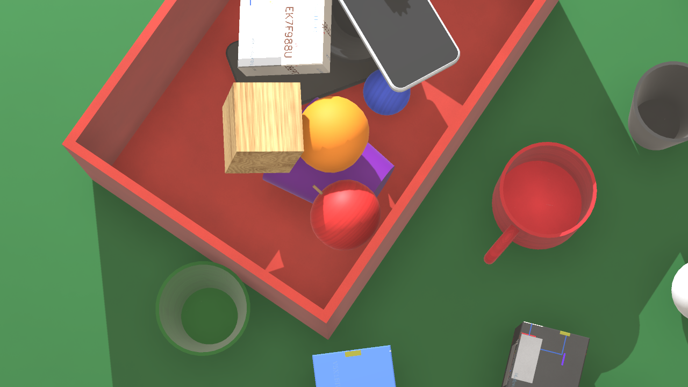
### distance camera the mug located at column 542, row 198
1.55 meters.

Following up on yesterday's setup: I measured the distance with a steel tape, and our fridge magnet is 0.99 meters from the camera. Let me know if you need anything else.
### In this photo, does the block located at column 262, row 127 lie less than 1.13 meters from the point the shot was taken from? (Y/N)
N.

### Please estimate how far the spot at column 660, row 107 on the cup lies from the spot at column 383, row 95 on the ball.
0.26 meters.

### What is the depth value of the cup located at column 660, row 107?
1.56 meters.

